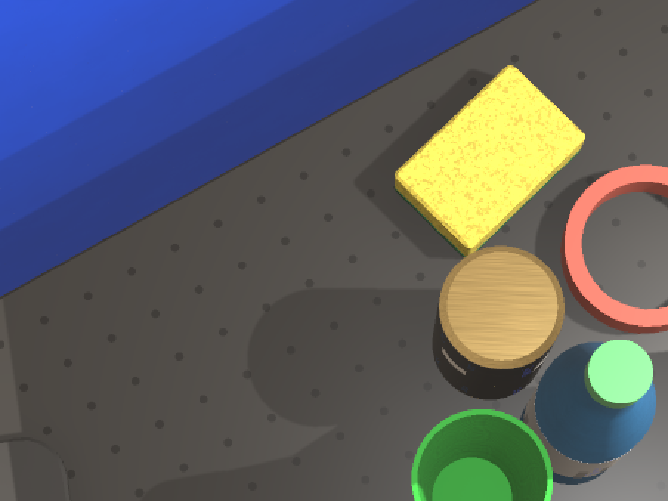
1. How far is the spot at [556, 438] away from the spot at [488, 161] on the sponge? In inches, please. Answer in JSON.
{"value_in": 8.1}
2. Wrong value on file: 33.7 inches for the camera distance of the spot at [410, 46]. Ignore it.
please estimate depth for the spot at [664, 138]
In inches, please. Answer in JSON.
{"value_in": 45}
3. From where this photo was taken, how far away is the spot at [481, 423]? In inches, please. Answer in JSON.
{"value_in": 40.2}
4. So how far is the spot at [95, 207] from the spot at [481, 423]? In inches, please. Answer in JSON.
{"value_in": 29.5}
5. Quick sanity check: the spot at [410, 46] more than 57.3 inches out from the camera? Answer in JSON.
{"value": true}
